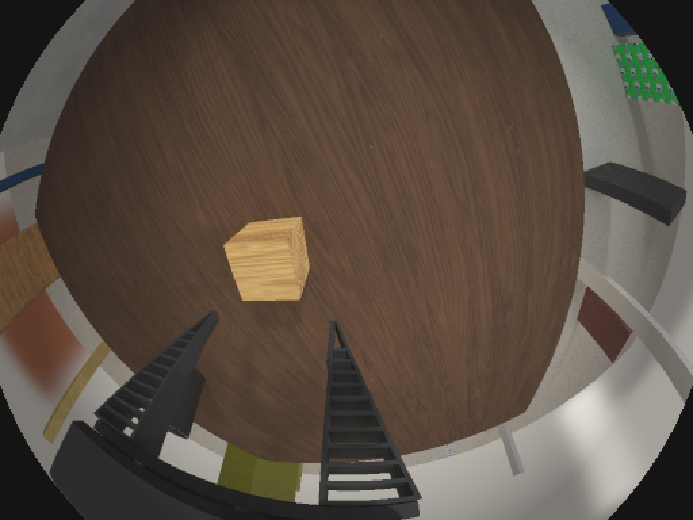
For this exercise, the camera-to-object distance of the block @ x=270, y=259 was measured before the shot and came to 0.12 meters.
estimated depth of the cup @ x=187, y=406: 0.2 meters
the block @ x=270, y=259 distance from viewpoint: 0.12 meters
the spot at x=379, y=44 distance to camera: 0.09 meters
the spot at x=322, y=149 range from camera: 0.13 meters
